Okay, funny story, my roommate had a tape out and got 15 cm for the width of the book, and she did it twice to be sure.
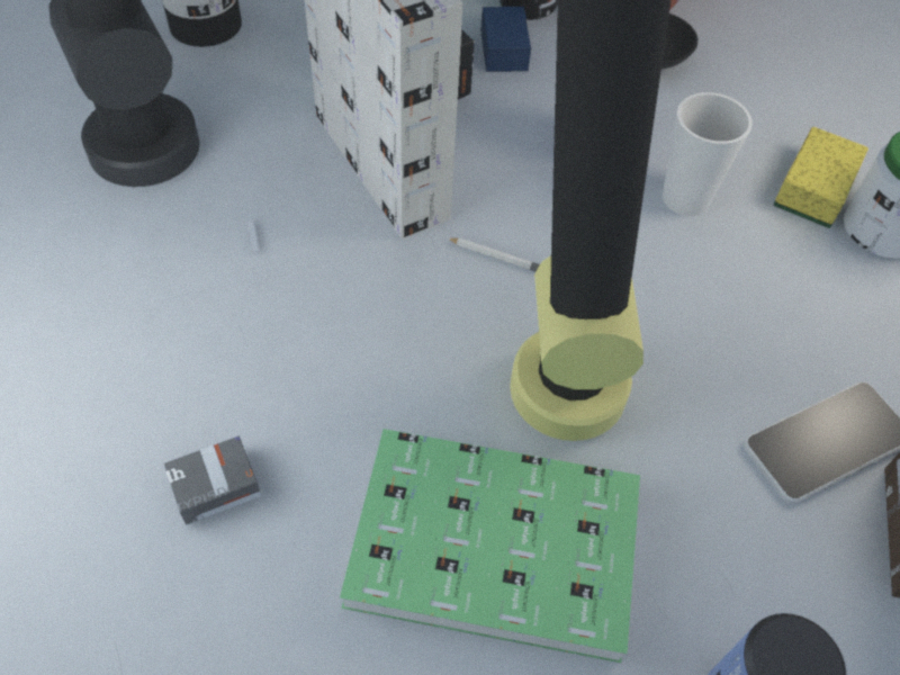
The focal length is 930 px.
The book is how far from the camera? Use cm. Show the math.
Actual size = 15.0 cm (as stated)
Endpoints: (481, 634), (516, 452)
Apparent size = sqrt((516 - 481)^2 + (634 - 452)^2) = 185 px
Depth = focal length * actual size / apparent size = 930 * 15.0 / 185 = 75.4 cm
